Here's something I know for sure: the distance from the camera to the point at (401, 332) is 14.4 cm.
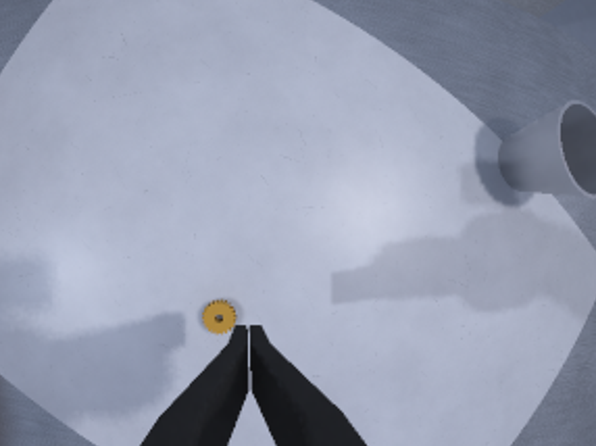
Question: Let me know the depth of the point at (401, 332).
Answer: Based on your figure, 14.4 cm.

